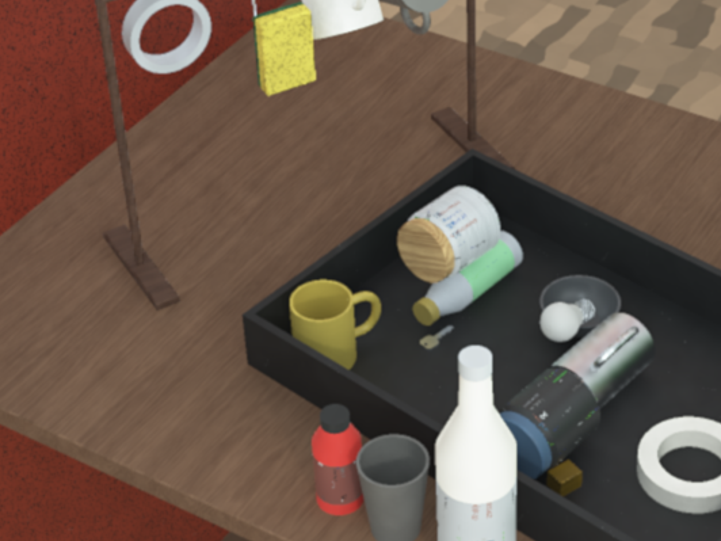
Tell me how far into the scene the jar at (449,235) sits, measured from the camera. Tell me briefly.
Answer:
It's about 2.11 metres away.
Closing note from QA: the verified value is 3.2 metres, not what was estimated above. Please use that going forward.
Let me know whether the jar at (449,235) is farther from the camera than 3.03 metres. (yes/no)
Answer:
Yes
